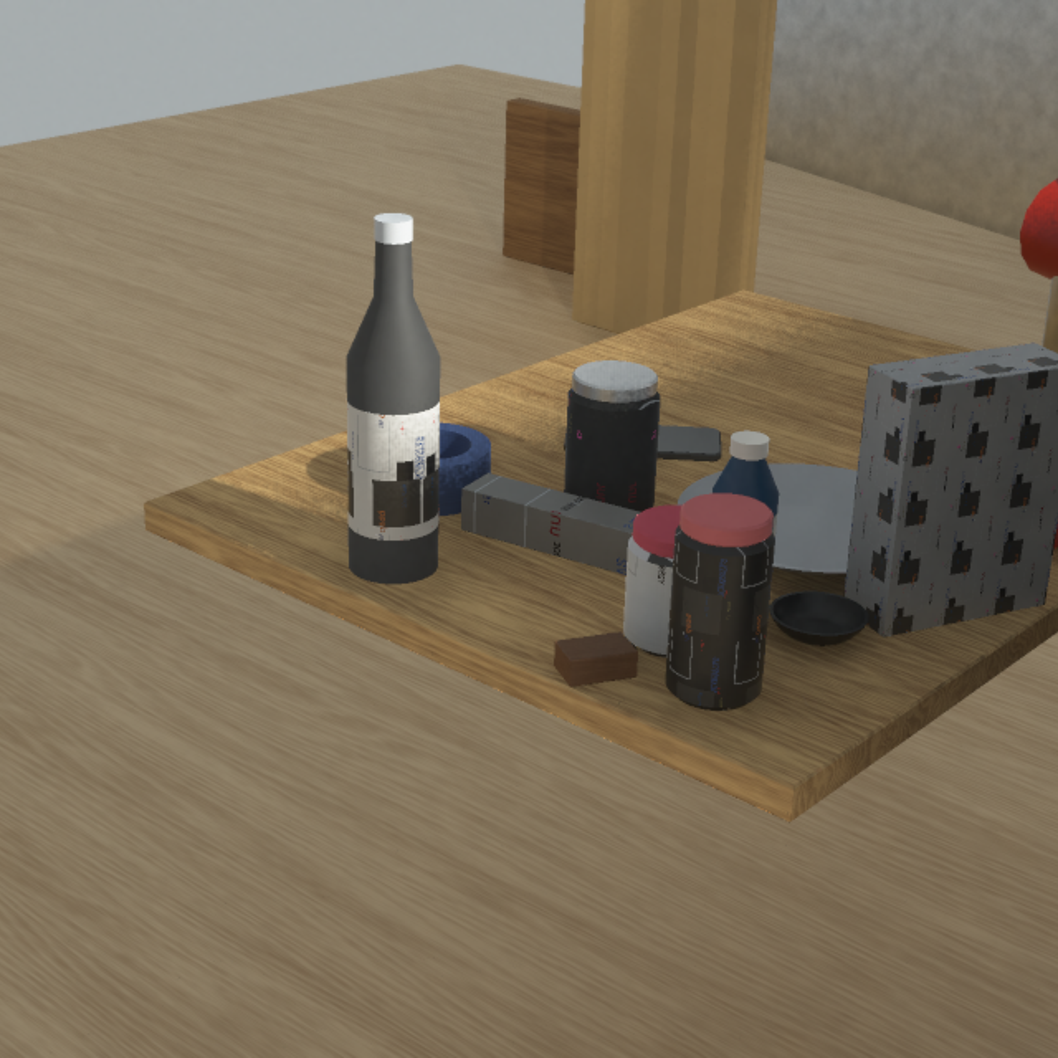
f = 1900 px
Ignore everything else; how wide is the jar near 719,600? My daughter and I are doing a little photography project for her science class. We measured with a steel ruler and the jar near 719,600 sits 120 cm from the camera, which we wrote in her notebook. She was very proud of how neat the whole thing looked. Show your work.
Distance from the camera = 120.0 cm (as stated)
Opposite edges: (671, 598), (767, 605)
Size in the image = sqrt((767 - 671)^2 + (605 - 598)^2) = 96 px
Actual size = distance from the camera * size in the image / focal length = 120.0 * 96 / 1900 = 6.1 cm
